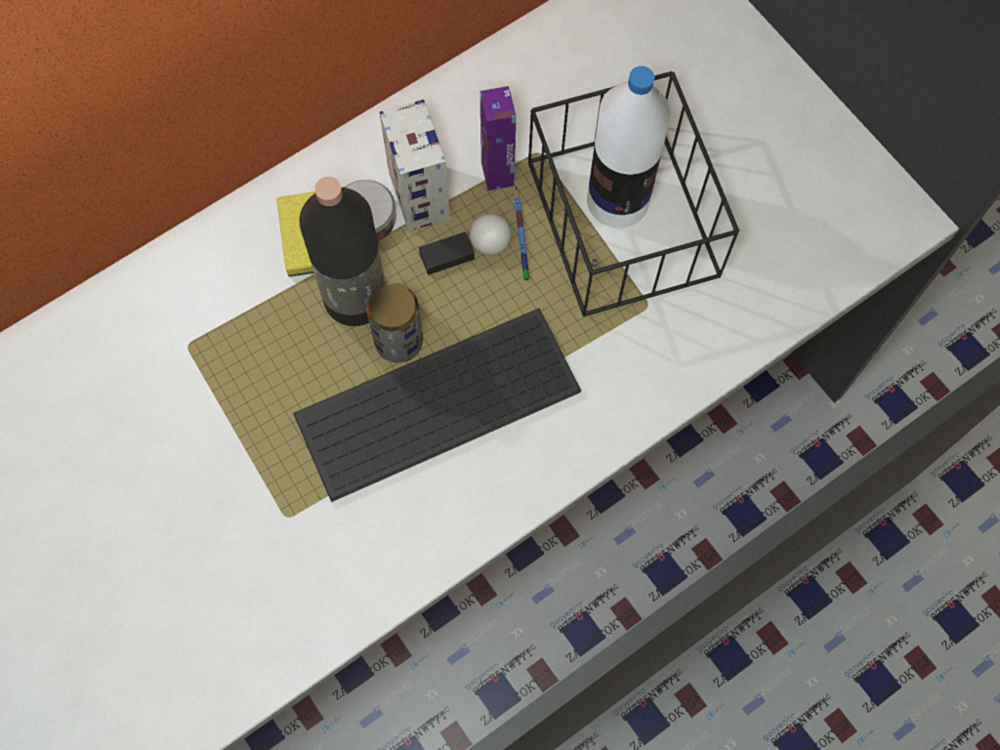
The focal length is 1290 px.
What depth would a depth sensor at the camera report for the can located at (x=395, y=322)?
About 162cm
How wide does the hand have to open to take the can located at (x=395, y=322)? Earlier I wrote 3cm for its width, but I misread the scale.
About 6cm
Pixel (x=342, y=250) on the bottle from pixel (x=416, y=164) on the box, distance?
About 19cm
